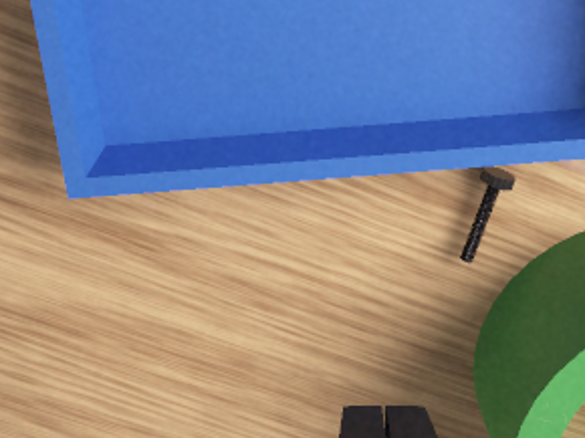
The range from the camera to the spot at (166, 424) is 11 inches.
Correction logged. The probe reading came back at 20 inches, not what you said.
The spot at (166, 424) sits 20 inches from the camera.
